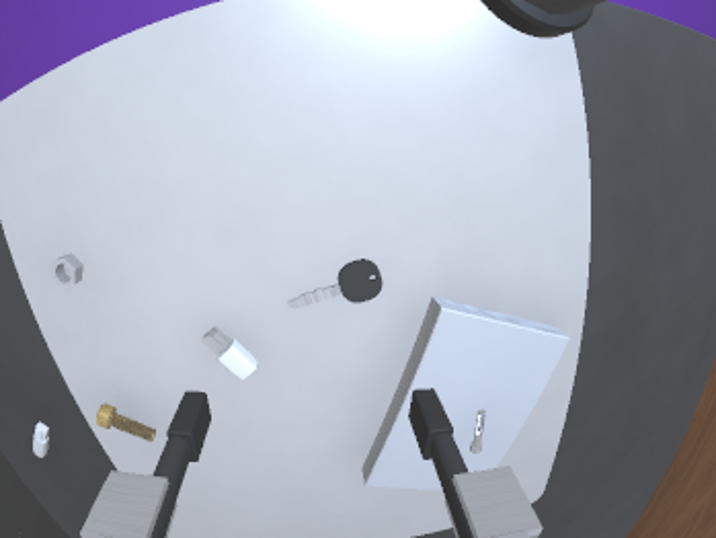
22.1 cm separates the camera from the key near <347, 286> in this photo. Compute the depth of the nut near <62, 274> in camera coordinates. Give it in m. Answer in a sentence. The camera is 0.193 m from the nut near <62, 274>.
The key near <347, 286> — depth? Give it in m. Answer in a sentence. That's 0.221 m.
